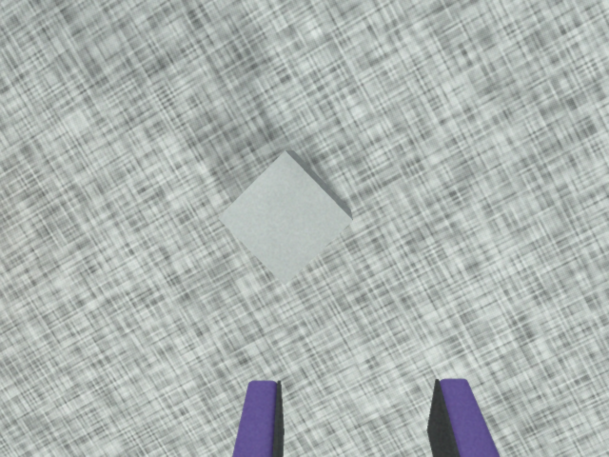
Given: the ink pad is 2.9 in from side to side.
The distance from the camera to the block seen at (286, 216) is 8 in.
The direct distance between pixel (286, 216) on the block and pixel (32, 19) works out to 6 in.
